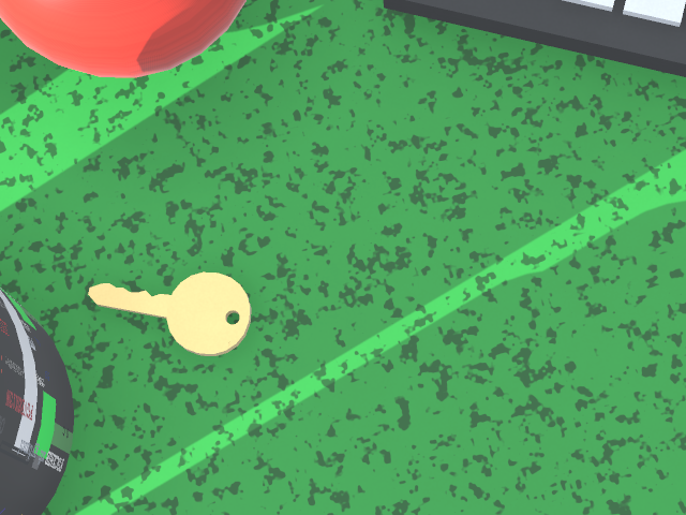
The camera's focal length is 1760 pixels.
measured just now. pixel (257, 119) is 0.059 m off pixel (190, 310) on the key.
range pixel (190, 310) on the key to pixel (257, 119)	0.059 m
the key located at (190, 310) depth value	0.488 m
